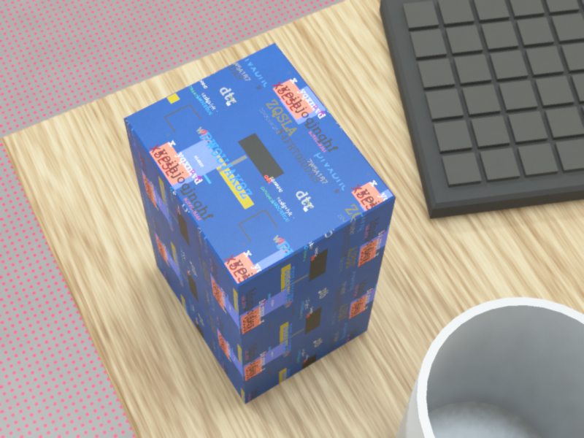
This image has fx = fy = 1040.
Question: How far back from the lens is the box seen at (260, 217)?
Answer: Roughly 14.3 inches.

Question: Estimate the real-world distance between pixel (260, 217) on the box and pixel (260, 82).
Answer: Looks like 2.3 inches.

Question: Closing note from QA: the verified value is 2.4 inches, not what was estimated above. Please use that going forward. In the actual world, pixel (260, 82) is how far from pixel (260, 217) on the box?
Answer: That's given as 2.4 inches.

